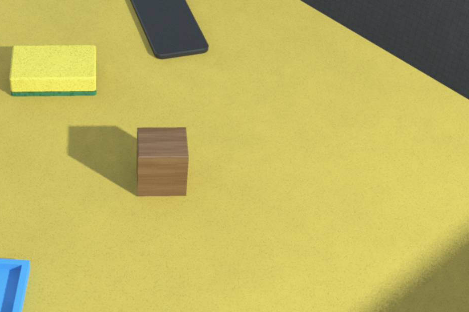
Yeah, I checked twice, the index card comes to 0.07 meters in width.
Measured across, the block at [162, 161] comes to 0.05 meters.
